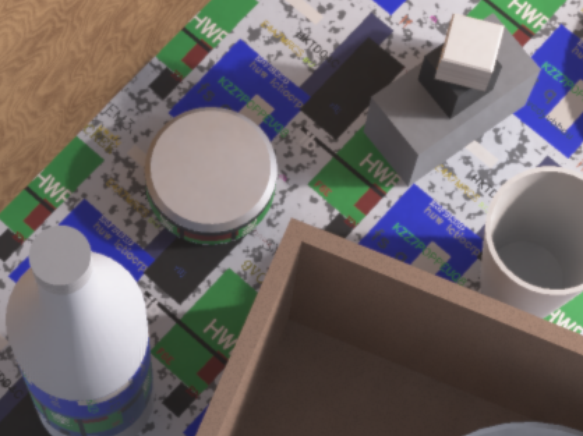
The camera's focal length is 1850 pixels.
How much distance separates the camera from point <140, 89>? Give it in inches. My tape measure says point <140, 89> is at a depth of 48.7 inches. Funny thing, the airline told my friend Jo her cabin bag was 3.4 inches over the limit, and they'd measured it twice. 48.7 inches.
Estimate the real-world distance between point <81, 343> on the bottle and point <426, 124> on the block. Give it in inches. 12.4 inches.
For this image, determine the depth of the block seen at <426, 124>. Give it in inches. 46.2 inches.
